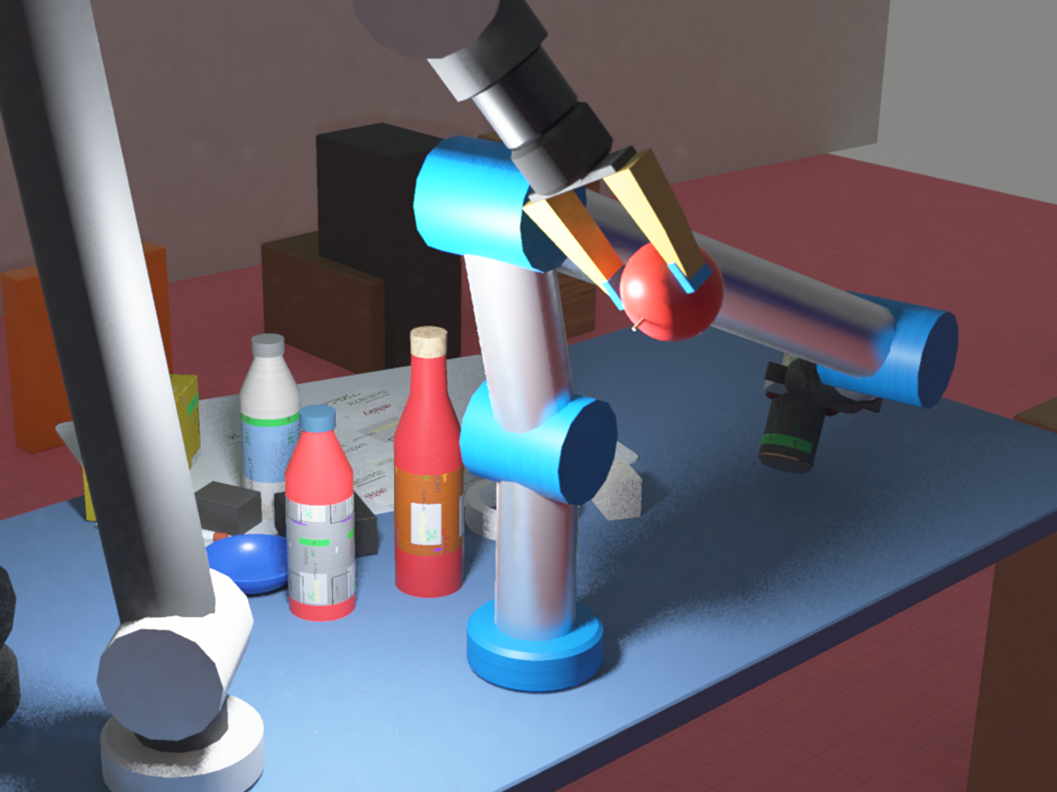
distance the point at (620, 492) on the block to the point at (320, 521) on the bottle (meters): 0.34
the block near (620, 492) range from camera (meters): 1.69
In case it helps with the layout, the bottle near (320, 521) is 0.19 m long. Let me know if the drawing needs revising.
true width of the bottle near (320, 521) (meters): 0.06
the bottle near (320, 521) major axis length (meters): 0.19
